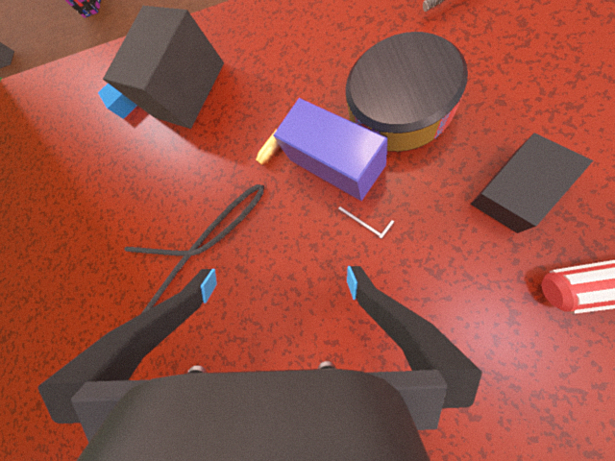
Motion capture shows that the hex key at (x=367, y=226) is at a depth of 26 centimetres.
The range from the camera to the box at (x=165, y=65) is 30 centimetres.
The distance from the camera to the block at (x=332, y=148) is 23 centimetres.
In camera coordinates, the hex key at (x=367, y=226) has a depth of 26 centimetres.
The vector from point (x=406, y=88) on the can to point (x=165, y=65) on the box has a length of 28 centimetres.
